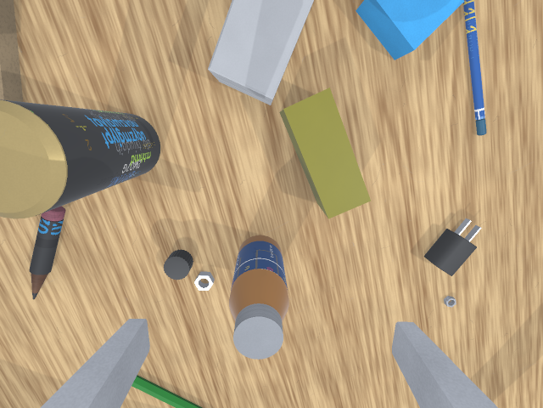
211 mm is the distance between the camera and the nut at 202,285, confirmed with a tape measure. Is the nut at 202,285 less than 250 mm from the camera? Yes.
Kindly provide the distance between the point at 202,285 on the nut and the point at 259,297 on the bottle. 87 mm.
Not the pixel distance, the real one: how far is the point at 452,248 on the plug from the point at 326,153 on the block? 114 mm.
